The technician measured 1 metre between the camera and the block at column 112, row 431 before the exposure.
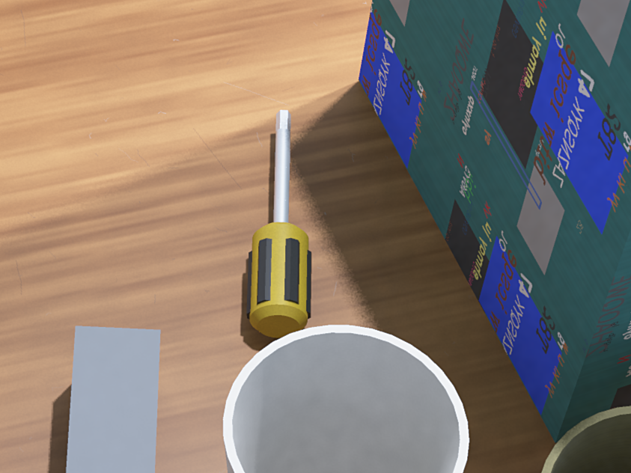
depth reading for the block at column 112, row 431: 1 metre
